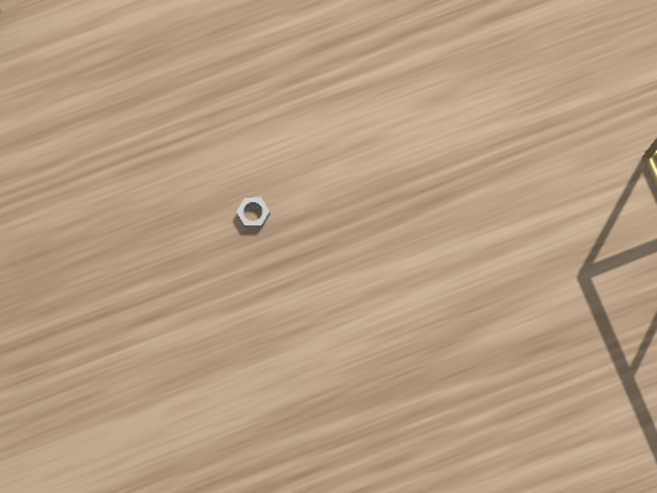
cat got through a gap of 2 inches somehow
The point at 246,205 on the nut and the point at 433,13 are 5 inches apart.
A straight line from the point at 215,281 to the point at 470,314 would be 4 inches long.
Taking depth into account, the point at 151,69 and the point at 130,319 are 5 inches apart.
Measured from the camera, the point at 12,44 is 27 inches away.
